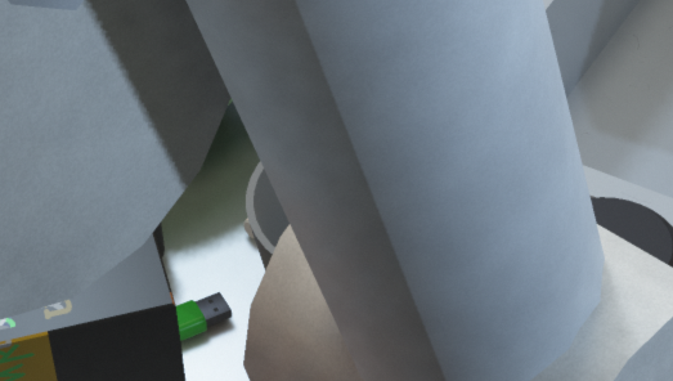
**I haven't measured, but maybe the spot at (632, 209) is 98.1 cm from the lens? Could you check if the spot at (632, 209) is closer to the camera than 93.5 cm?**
yes

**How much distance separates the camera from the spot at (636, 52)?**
Somewhere near 100.4 cm.

